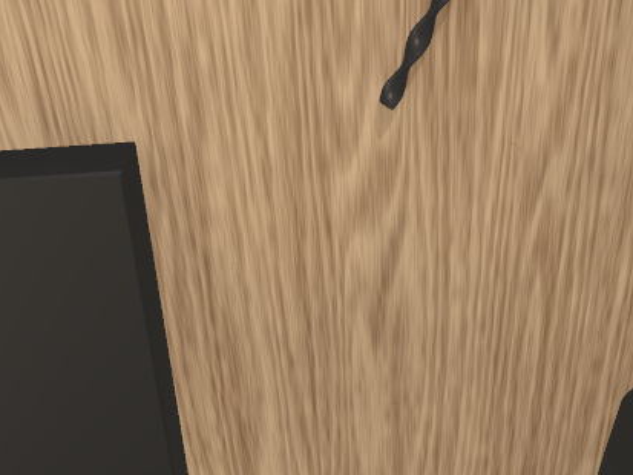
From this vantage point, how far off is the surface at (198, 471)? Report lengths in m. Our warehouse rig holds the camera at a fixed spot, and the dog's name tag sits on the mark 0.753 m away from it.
0.24 m
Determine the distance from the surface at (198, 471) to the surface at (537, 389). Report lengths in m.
0.118 m
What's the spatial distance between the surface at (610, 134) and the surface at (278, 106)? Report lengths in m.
0.09 m
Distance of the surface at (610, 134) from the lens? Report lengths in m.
0.197 m
